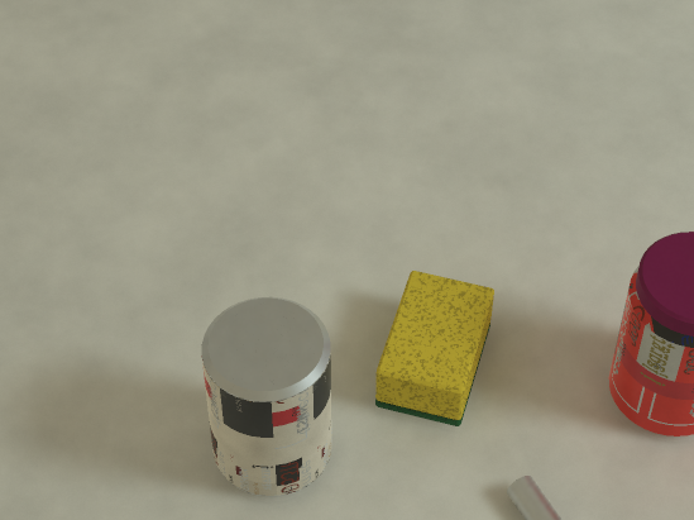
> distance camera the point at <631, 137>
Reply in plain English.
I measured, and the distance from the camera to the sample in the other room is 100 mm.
About 1156 mm.
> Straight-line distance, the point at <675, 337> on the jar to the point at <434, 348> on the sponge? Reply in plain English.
Just about 153 mm.
